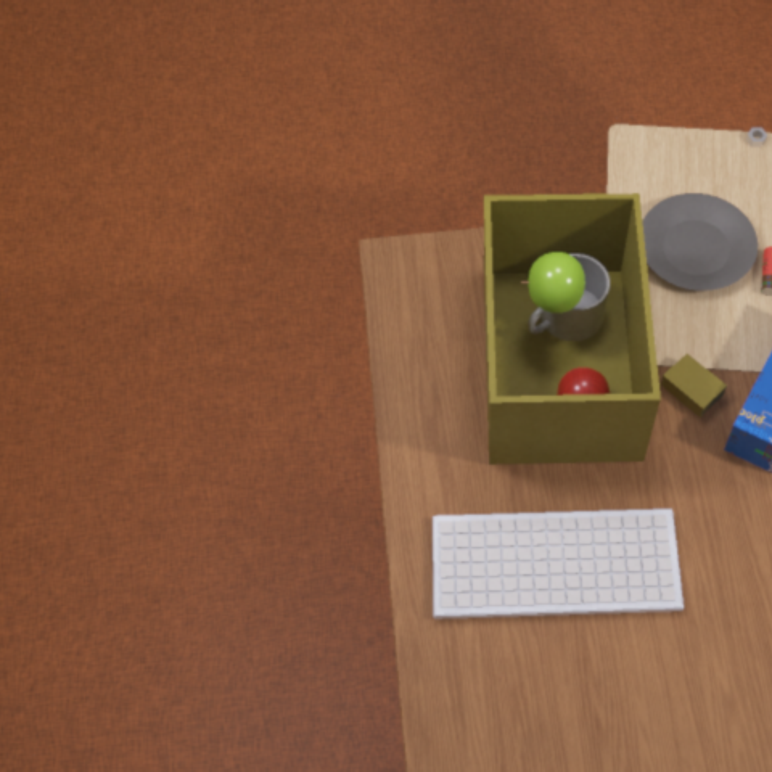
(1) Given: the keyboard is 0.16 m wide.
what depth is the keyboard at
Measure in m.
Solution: 1.94 m
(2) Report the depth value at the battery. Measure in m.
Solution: 2.2 m
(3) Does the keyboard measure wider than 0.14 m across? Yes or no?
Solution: Yes
